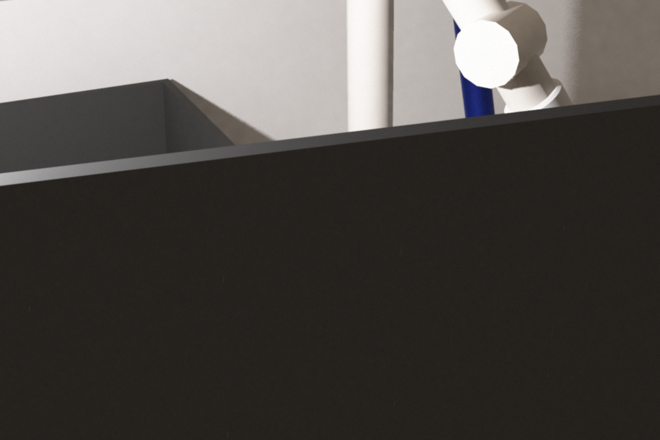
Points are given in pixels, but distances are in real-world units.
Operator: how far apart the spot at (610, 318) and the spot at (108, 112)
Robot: 40.8 in or so.
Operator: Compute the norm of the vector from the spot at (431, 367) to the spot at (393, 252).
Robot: Around 4.7 in, point to point.
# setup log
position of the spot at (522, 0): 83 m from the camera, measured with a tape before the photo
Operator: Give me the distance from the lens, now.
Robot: It looks closer to 83.4 in, so I'd double-check that 83 m.
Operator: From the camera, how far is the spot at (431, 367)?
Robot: Its depth is about 41.2 in.
